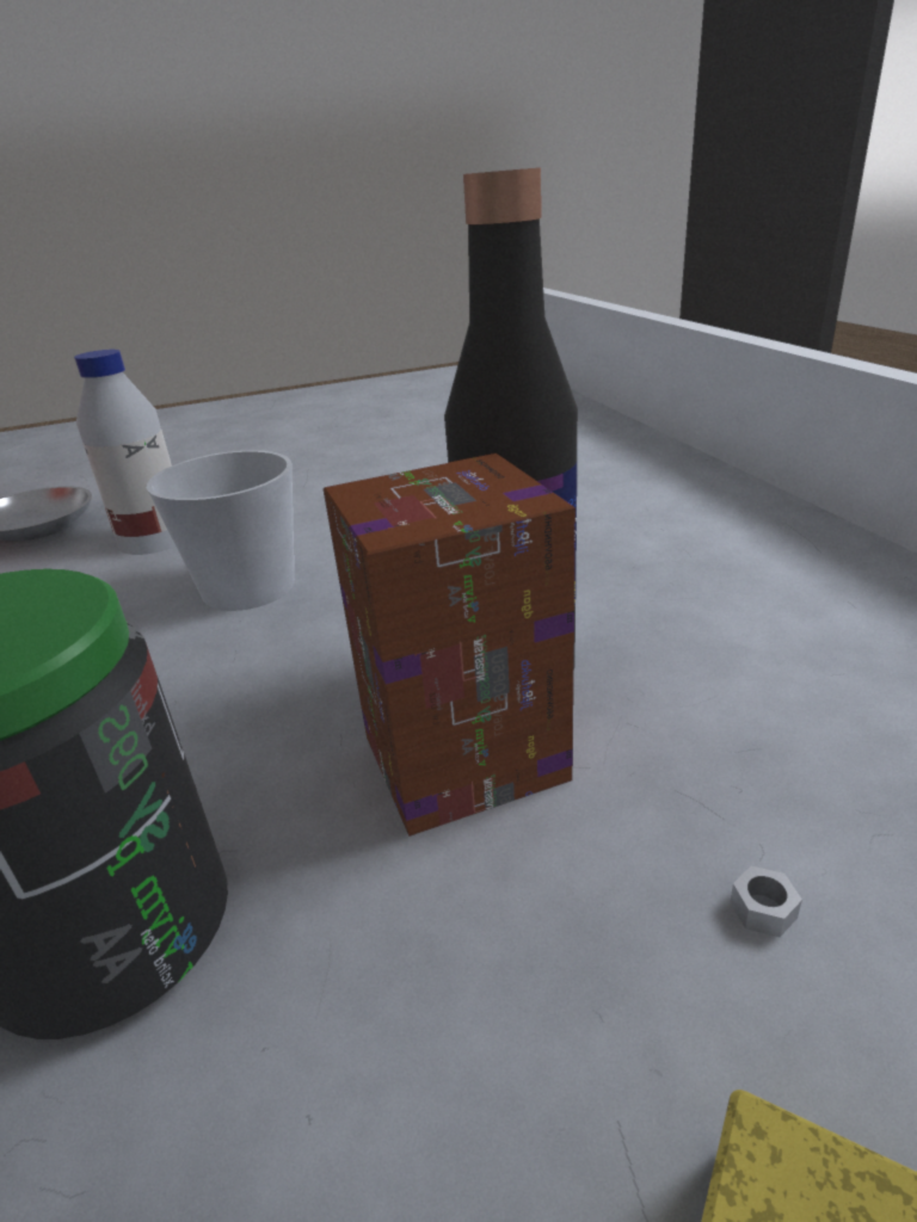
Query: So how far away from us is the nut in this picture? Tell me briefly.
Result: Depth: 24.5cm.
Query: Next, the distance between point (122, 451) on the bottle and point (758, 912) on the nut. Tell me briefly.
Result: Close to 48.8cm.
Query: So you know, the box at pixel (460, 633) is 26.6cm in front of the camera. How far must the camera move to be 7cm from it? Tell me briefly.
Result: That comes to 19.6cm.
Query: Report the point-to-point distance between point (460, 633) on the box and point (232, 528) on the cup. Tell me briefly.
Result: Straight line: 23.4cm.
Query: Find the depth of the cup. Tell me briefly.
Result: It's 44.5cm away.
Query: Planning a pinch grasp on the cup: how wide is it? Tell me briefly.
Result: 7.4cm
